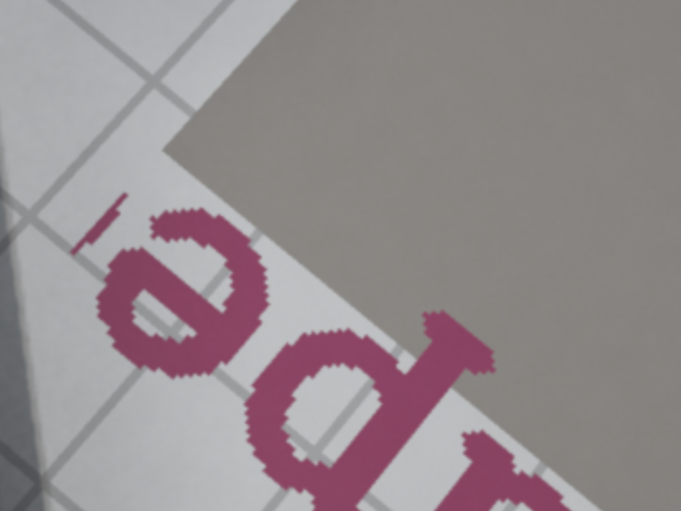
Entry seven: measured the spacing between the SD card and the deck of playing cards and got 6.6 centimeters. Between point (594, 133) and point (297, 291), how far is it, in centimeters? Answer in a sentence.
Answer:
Between point (297, 291) and point (594, 133), the distance is 3.5 centimeters.
